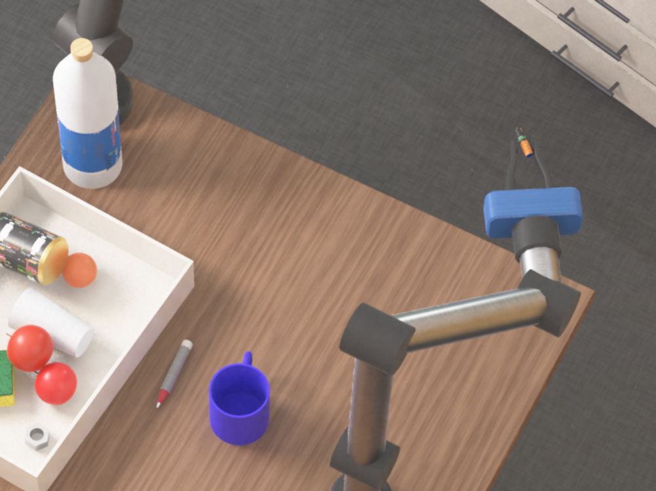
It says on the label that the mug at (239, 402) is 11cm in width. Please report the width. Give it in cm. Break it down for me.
True size ≈ 11.0 cm (as stated)
Answer: 11.0 cm
